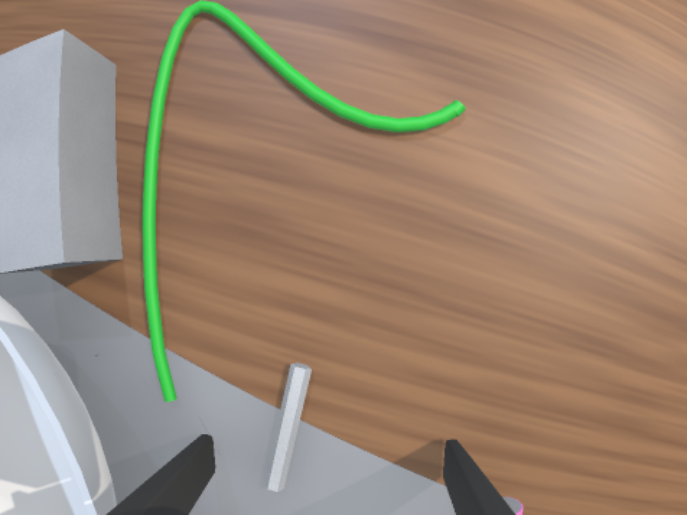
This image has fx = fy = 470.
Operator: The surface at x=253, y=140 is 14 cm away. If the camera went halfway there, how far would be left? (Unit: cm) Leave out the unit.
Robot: 7
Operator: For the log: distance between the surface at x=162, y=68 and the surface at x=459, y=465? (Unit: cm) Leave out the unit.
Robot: 14.9
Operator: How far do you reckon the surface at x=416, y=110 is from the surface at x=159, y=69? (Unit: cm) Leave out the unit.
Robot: 8.3
